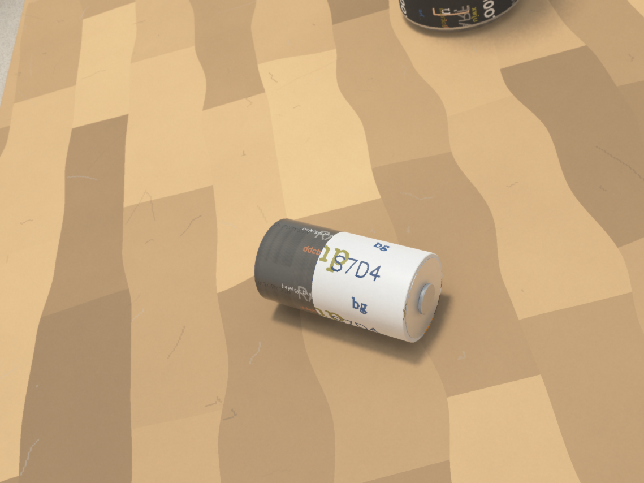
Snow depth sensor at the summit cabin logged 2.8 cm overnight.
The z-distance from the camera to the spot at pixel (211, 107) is 33.7 cm.
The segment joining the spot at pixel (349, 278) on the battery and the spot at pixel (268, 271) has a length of 2.7 cm.
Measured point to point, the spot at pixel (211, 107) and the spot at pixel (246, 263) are 9.5 cm apart.
